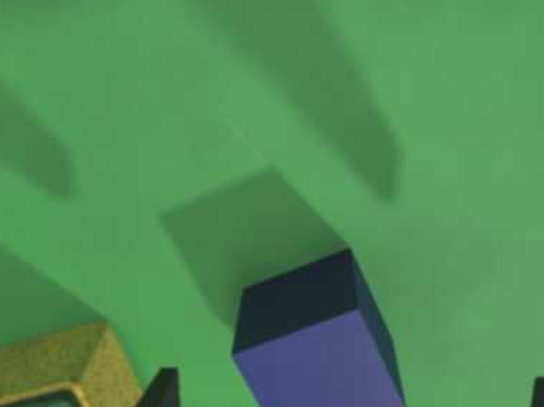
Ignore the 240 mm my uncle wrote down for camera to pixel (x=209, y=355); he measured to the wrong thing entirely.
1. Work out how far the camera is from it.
Pixel (x=209, y=355) sits 208 mm from the camera.
